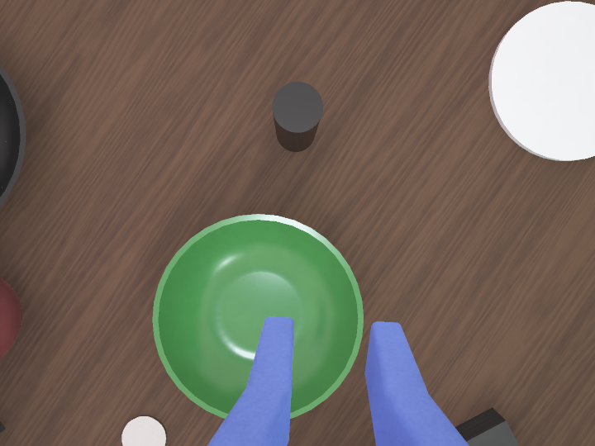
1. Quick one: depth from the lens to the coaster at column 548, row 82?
~27 cm.
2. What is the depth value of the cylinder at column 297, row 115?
~20 cm.
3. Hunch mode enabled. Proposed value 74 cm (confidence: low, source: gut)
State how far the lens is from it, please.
~20 cm.
